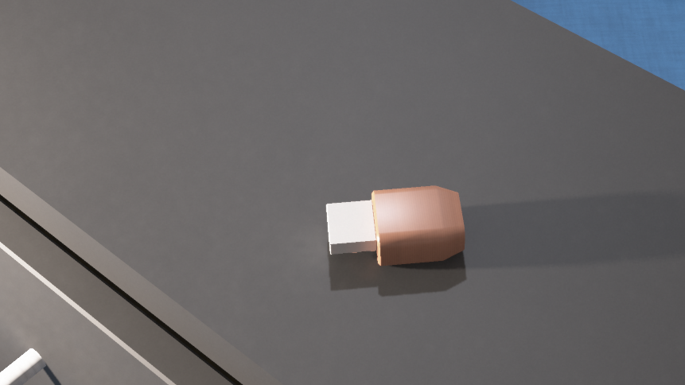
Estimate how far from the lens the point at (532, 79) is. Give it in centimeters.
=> 37.4 centimeters
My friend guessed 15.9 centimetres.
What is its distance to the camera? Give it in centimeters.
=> 37.4 centimeters
